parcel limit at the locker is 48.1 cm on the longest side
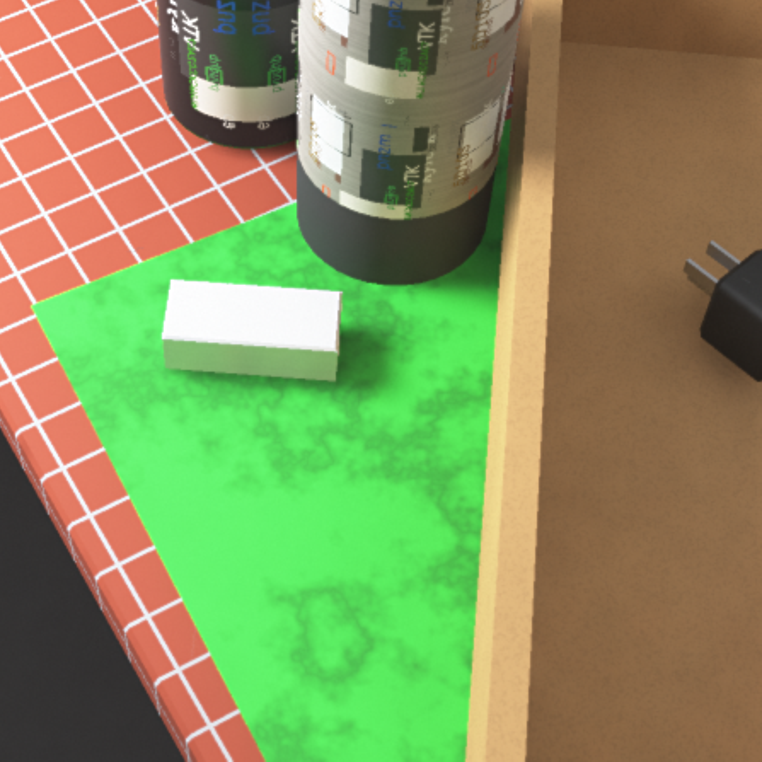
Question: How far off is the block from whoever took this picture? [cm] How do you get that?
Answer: Actual size: about 3.2 cm
Endpoints: (248, 374), (254, 287)
Size in the image = sqrt((254 - 248)^2 + (374 - 287)^2) = 87 px
Focal length: about 1600 px
Depth = focal length * actual size / size in the image = 1600 * 3.2 / 87 = 58.9 cm
